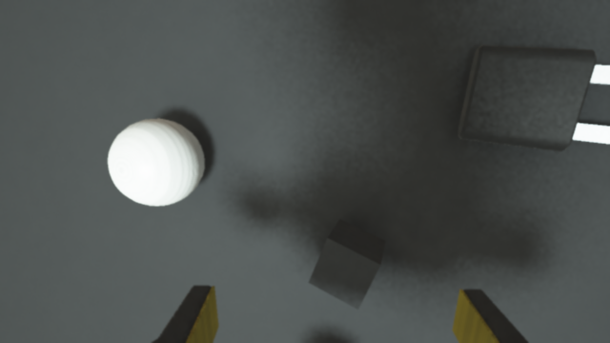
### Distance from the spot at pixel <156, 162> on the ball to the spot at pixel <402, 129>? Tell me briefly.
Just about 122 millimeters.

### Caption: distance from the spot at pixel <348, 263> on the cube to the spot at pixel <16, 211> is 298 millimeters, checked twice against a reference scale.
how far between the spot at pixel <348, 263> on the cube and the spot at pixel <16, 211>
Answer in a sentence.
It comes to 298 millimeters.

